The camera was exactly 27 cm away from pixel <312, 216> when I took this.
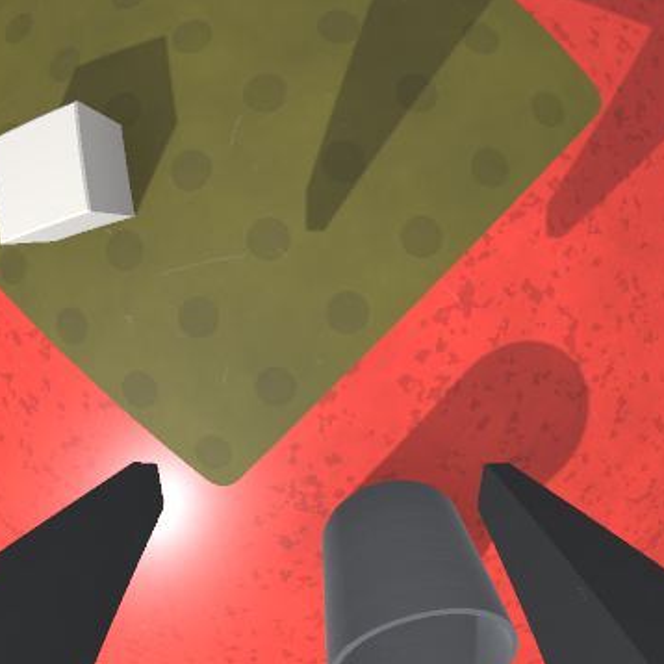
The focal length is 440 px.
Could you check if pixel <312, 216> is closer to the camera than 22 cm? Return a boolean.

False

